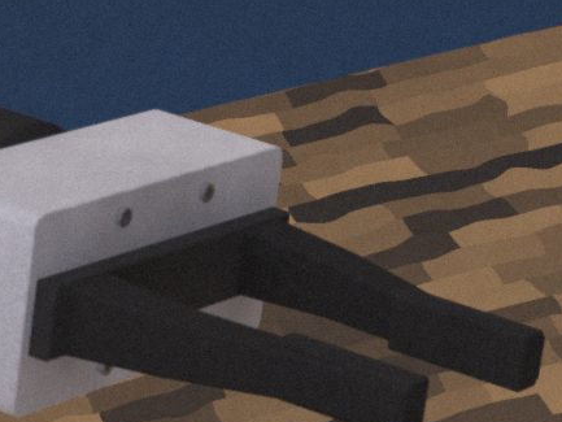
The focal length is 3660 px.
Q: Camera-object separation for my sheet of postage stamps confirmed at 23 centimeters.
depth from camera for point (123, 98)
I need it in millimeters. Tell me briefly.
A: About 3008 mm from the camera.
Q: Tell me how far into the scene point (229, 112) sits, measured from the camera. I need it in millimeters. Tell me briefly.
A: Close to 1357 mm.
